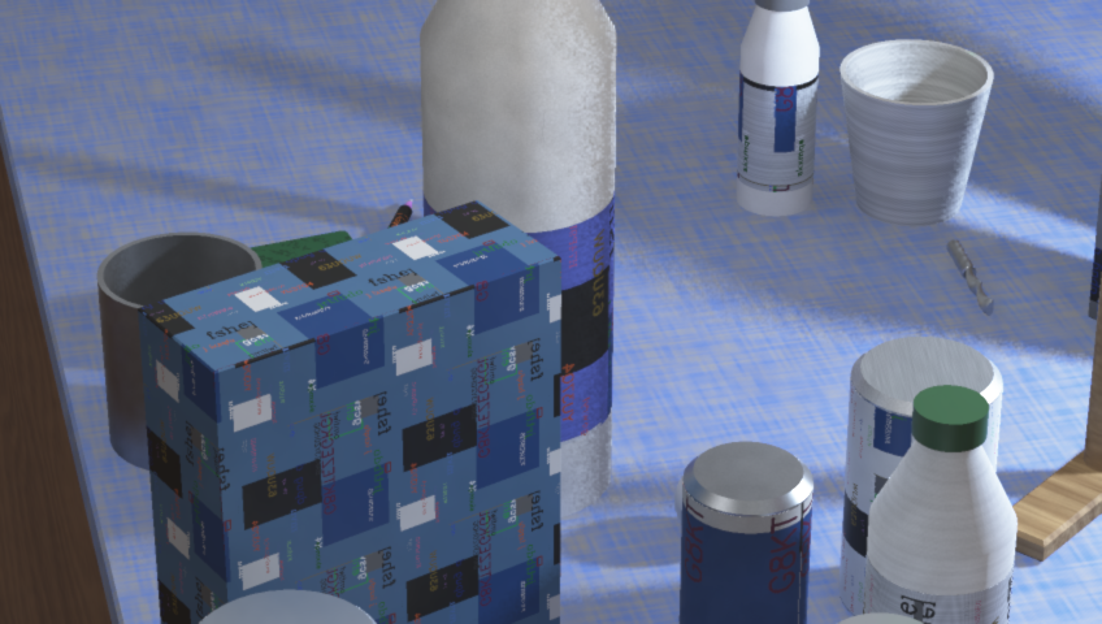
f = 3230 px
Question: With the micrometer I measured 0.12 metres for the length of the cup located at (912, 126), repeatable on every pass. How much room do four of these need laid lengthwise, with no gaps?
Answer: 0.48 metres

